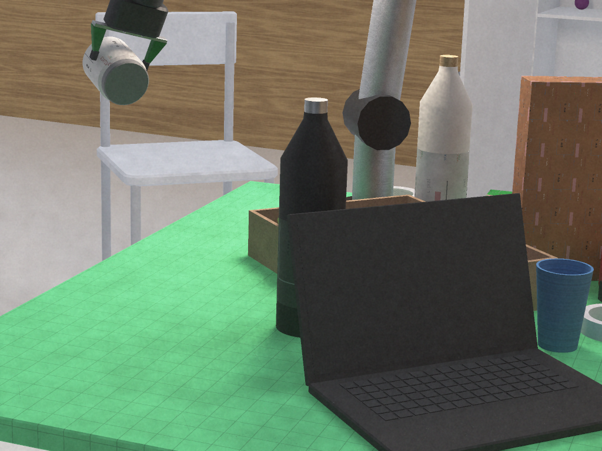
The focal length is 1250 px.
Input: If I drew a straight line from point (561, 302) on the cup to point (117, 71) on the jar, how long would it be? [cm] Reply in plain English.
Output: Just about 82 cm.
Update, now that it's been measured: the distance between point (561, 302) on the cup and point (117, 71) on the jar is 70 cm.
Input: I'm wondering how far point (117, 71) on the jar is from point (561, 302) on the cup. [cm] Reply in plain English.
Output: It's 70 cm, as stated.
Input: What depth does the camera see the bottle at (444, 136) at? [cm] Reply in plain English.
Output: Depth: 175 cm.
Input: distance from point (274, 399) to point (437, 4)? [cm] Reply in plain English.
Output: I get 359 cm.
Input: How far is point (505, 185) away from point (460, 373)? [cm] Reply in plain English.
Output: Straight line: 175 cm.
